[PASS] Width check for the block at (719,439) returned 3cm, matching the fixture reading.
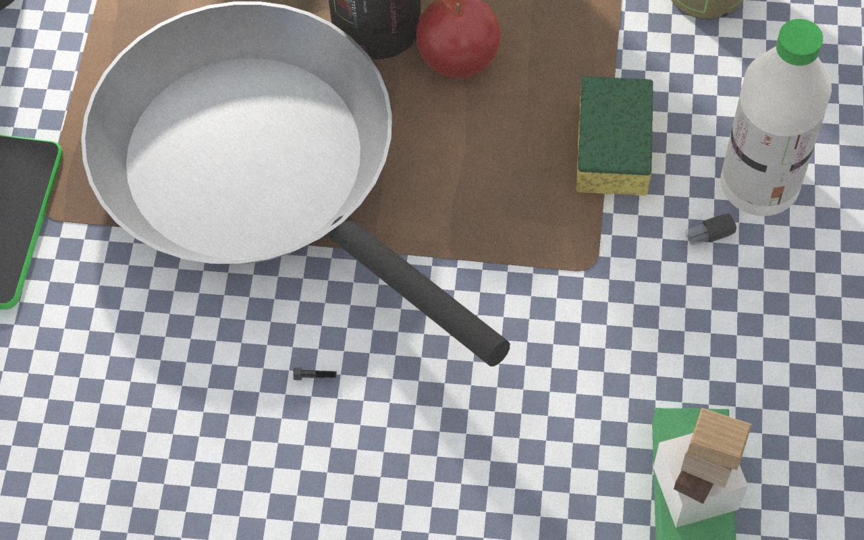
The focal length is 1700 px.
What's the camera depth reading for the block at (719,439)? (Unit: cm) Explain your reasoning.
True size = 3.0 cm, as given
Edge pixels: (694, 430), (744, 447)
Size in the image = √((744 - 694)² + (447 - 430)²) = 53 px
Depth = focal length · true size / size in the image = 1700 · 3.0 / 53 = 96.2 cm
